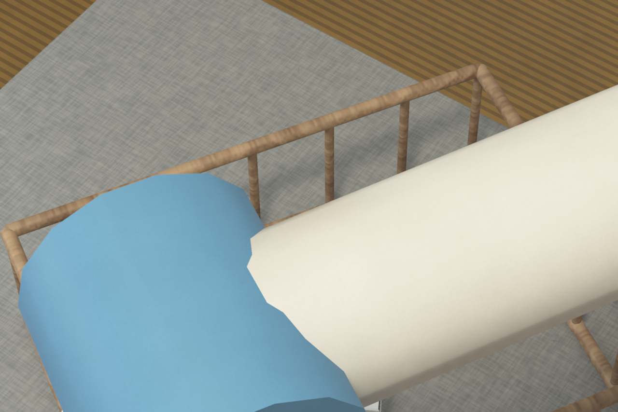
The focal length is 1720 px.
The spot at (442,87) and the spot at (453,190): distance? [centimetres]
48.4 centimeters.
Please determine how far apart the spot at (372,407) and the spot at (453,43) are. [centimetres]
150.6 centimeters.
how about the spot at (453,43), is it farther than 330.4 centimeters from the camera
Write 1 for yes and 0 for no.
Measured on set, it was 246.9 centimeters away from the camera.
0
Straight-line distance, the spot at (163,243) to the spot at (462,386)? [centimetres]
51.6 centimeters.
